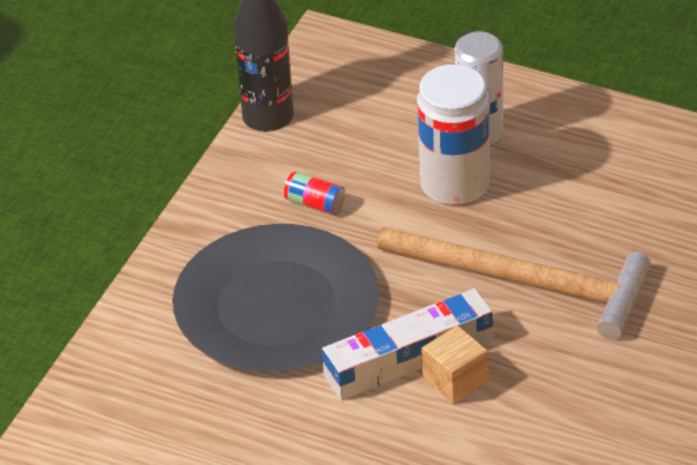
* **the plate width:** 0.22 m
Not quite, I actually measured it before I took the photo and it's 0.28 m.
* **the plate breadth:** 0.28 m
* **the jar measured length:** 0.2 m
